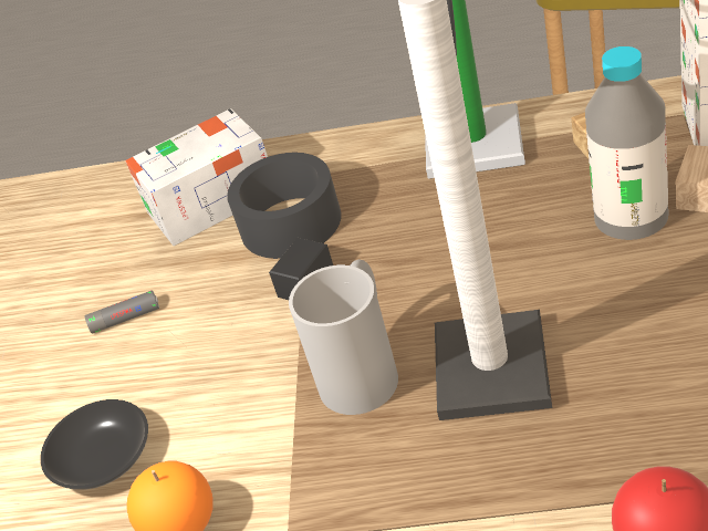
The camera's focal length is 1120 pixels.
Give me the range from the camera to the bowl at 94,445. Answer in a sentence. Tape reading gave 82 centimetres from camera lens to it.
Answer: It's 82 centimetres away.
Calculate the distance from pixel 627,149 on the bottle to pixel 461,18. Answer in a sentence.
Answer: It comes to 18.3 centimetres.
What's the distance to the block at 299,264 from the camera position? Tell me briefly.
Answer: 87.8 centimetres from the camera.
